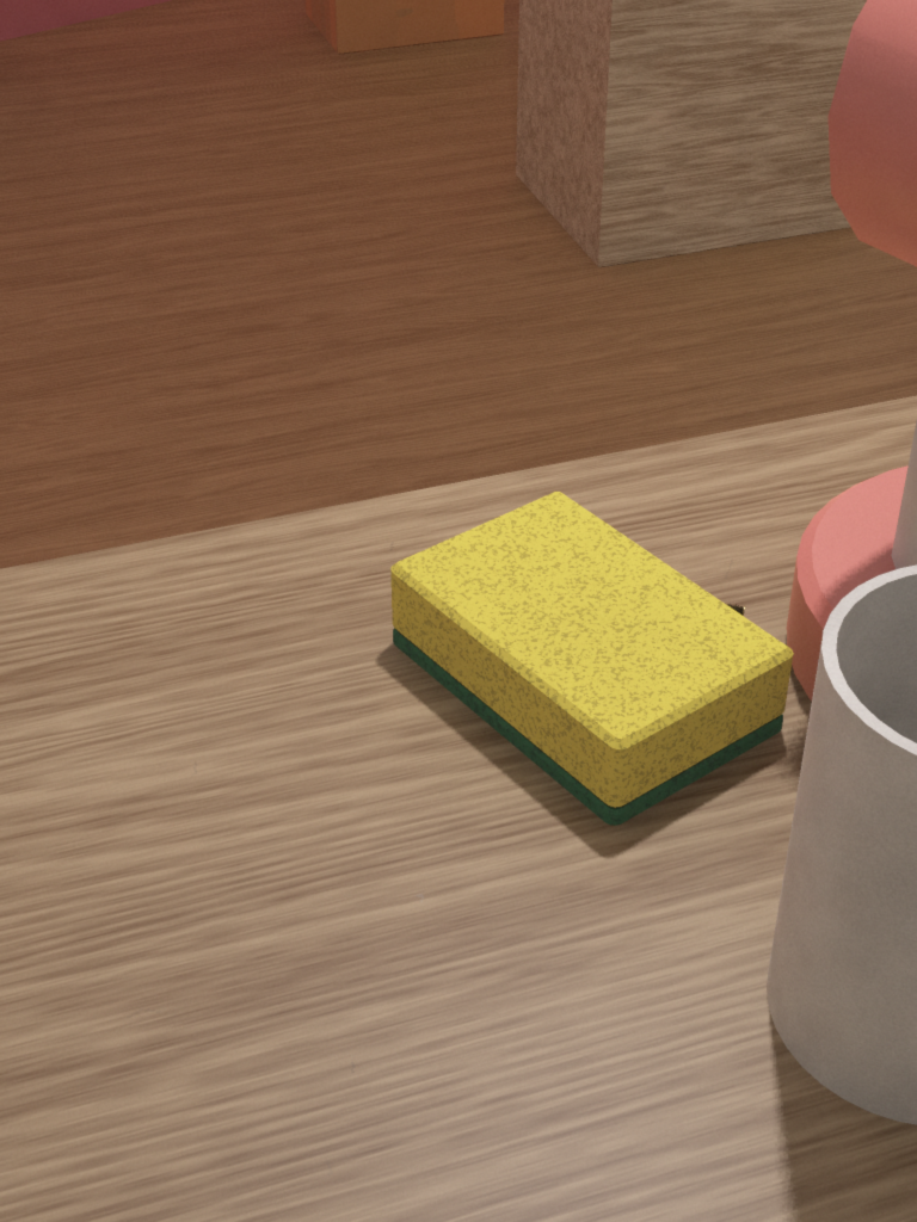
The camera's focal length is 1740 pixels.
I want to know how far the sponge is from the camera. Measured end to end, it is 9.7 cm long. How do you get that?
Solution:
True size ≈ 9.7 cm (from the question)
Edges: (459, 534), (727, 760)
Size in the image = √((727 - 459)² + (760 - 534)²) = 351 px
Depth = focal length × true size / size in the image = 1740 × 9.7 / 351 = 48.1 cm
